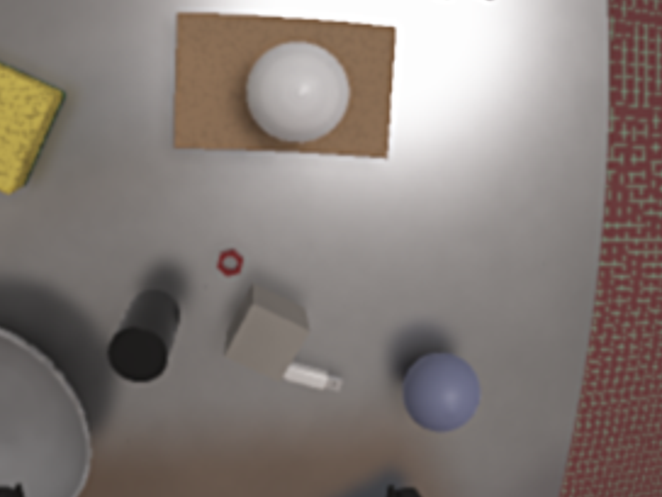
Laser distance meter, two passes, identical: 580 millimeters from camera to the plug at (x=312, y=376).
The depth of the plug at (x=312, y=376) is 580 millimeters.
